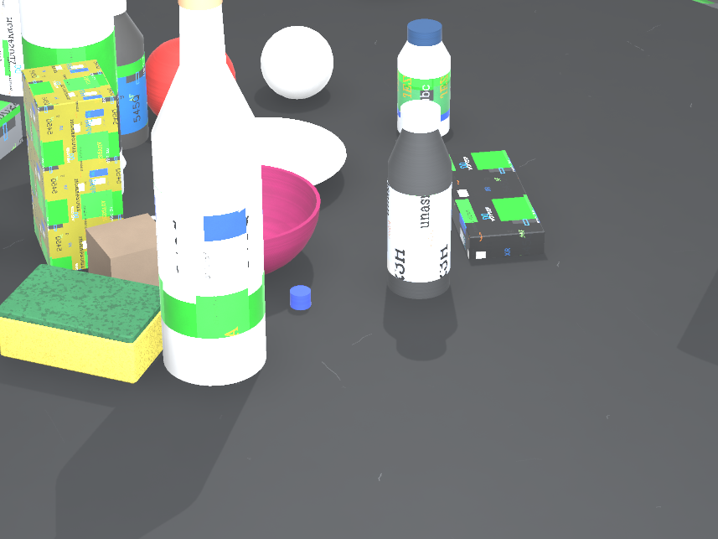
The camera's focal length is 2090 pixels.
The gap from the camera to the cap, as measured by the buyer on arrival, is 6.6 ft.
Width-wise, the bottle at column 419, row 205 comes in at 0.2 ft.
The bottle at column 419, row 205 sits 6.5 ft from the camera.
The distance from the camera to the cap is 6.6 ft.
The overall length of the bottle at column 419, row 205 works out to 0.7 ft.
